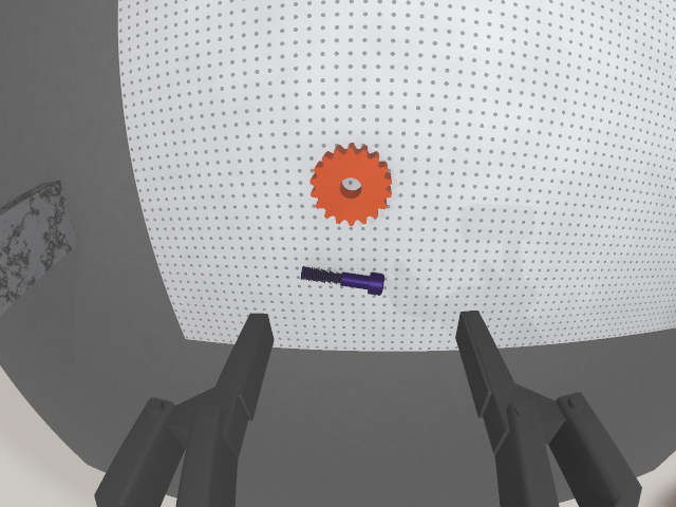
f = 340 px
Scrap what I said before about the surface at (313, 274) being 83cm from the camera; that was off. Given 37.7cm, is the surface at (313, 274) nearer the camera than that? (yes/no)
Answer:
Yes.
